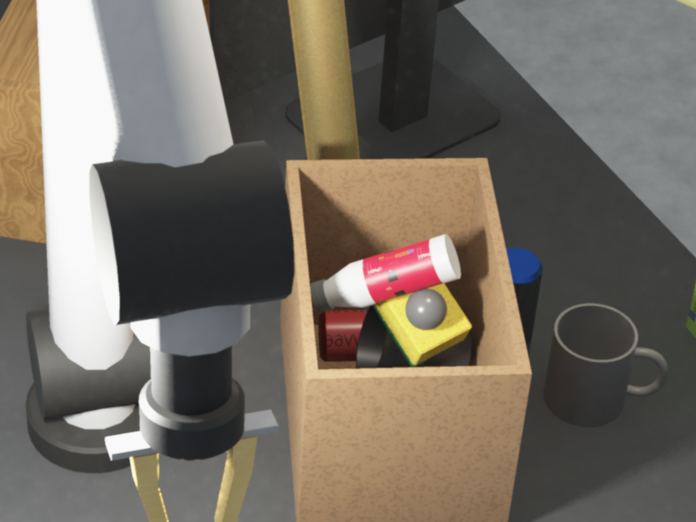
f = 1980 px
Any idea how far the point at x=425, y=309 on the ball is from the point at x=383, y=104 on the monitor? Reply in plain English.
The distance from the point at x=425, y=309 on the ball to the point at x=383, y=104 on the monitor is 1.7 ft.
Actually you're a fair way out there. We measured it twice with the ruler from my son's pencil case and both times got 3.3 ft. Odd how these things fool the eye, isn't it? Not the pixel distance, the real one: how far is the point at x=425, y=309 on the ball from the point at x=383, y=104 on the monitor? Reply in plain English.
In the real scene, the point at x=425, y=309 on the ball and the point at x=383, y=104 on the monitor are separated by 3.3 ft, point to point.
